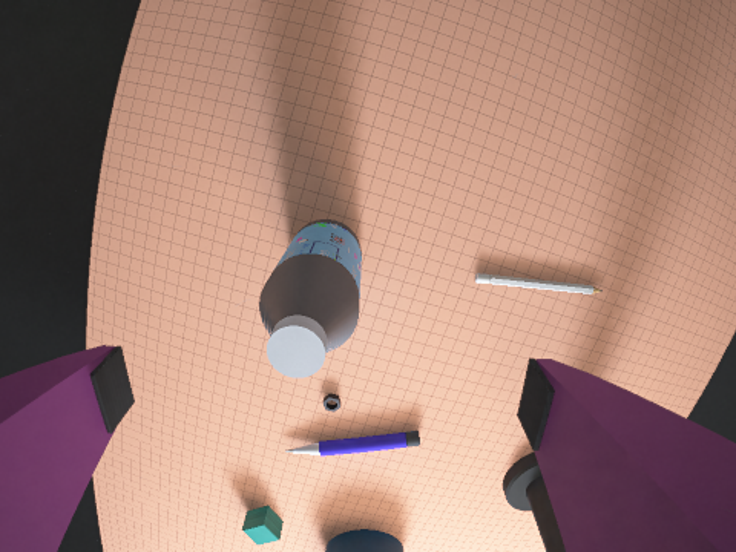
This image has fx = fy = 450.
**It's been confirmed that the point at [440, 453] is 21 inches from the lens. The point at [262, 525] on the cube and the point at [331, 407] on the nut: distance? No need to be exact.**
8 inches

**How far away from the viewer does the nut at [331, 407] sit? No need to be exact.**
20 inches

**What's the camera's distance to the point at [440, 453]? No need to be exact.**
21 inches

